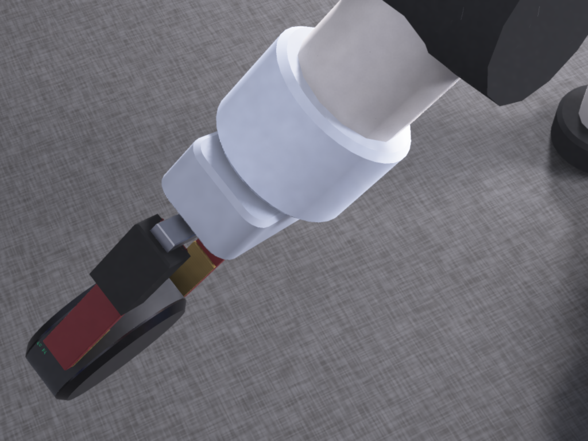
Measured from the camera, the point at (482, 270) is 78.5 centimeters away.
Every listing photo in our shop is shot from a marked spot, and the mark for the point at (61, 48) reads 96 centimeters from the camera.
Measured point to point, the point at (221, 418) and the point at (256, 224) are 37.8 centimeters apart.
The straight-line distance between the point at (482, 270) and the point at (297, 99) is 48 centimeters.
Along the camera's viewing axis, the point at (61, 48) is 96 centimeters out.
